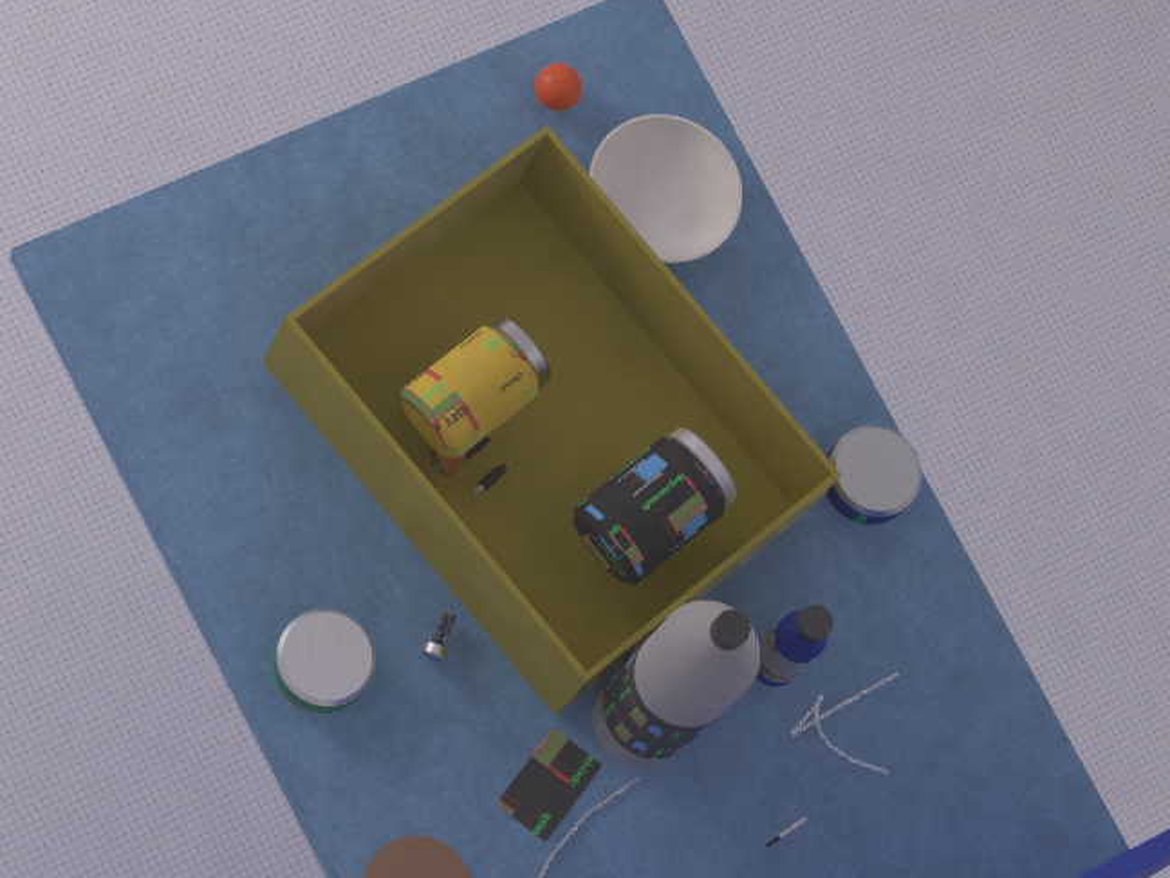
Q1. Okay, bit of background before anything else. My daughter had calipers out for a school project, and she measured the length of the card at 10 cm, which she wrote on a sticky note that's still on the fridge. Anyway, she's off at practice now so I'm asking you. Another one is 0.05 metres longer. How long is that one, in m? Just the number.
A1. 0.15

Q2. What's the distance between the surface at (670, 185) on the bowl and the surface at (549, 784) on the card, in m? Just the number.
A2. 0.68

